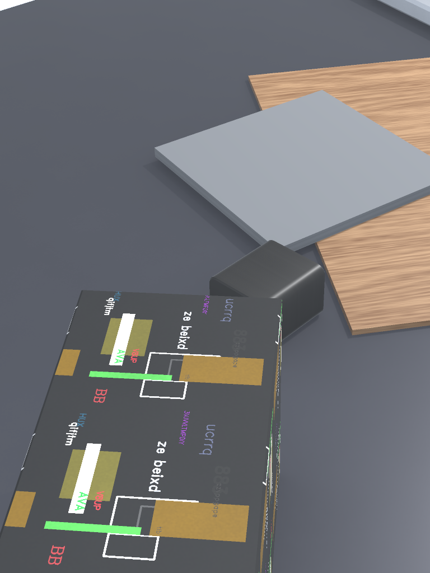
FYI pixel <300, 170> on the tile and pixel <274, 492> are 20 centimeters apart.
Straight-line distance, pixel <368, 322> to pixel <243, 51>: 24.1 centimeters.
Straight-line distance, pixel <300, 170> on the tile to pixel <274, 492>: 20 centimeters.
